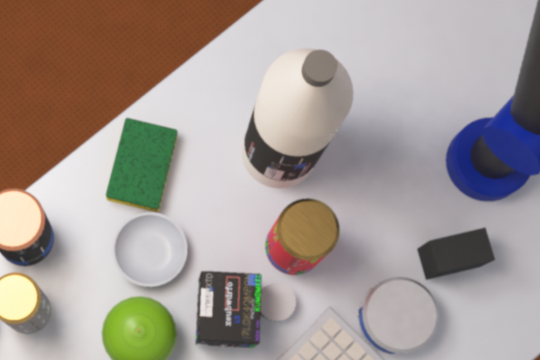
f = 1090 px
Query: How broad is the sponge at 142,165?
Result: Close to 0.063 metres.
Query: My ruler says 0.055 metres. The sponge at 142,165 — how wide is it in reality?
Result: Based on your figure, 0.055 metres.
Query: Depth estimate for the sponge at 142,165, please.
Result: The camera is 1.097 metres from the sponge at 142,165.
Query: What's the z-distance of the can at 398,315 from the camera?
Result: 1.061 metres from the camera.
